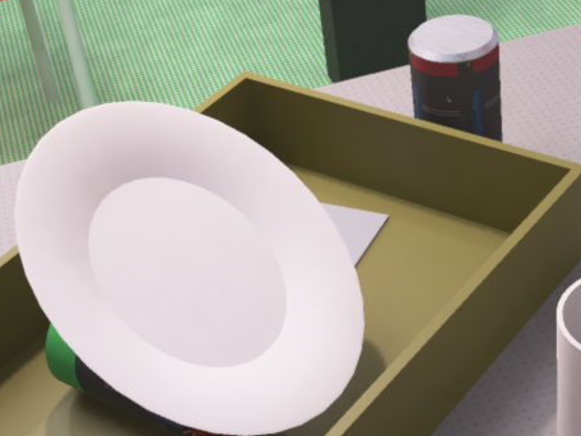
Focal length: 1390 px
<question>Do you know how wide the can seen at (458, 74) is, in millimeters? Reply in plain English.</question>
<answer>The width across the can seen at (458, 74) works out to 64 mm.</answer>
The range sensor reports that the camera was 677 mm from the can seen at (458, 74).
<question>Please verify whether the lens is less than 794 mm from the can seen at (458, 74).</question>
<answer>Yes</answer>
